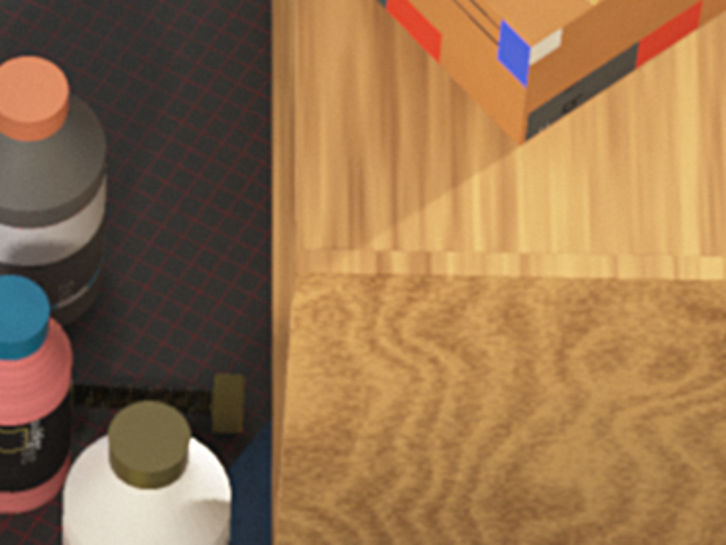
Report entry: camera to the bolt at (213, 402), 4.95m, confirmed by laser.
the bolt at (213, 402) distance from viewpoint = 4.95m
